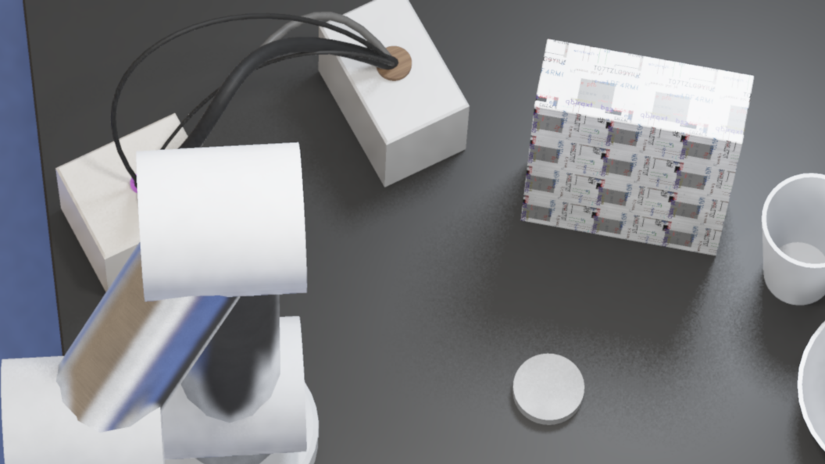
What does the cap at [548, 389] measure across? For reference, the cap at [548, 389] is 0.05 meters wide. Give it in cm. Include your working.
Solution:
Actual span = 5.0 cm (your figure)
There's nothing to calculate: the width is 5.0 cm.
